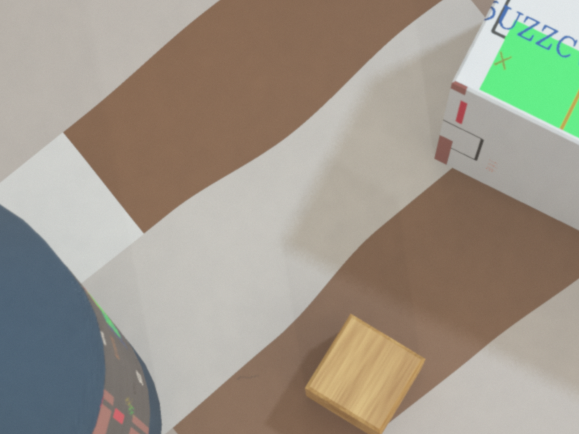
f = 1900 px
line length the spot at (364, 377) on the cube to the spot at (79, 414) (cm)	16.7
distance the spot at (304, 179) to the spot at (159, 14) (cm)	7.2
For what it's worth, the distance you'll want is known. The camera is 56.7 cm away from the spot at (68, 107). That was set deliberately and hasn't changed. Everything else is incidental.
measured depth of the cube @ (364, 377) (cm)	52.5
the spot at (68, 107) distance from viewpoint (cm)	56.7
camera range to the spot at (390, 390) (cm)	52.4
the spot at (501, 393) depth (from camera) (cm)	54.8
